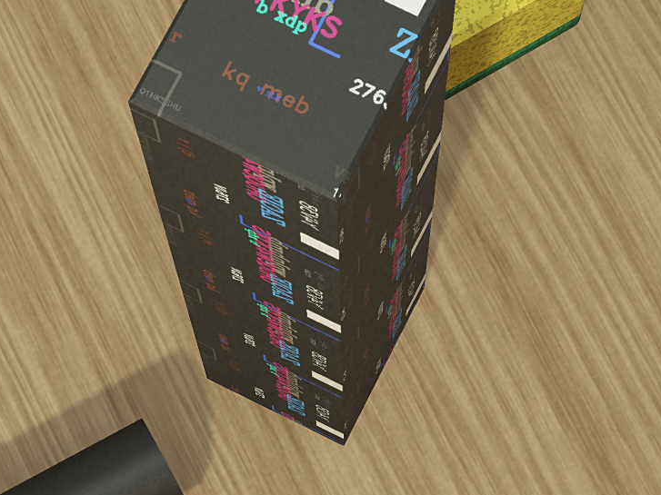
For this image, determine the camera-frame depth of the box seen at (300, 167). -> About 37.7cm from the camera.
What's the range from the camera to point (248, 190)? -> 39.6cm or so.
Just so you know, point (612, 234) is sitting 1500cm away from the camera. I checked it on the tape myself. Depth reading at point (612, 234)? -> That 1500cm doesn't fit this picture. I'd estimate 59.2cm.
